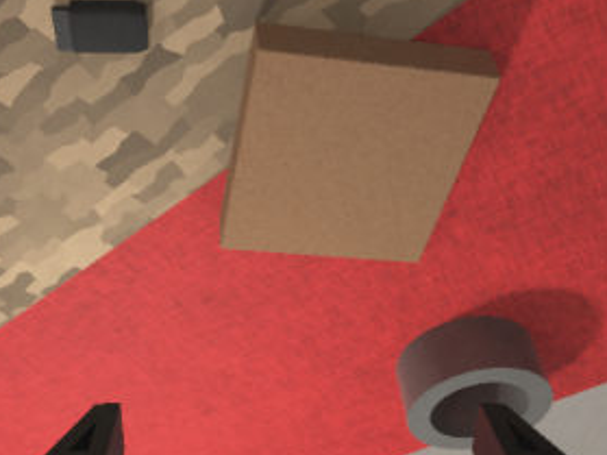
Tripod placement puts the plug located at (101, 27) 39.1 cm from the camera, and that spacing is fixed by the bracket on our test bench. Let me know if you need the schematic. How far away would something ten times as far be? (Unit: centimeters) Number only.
391
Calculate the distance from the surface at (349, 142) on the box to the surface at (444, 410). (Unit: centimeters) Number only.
29.9
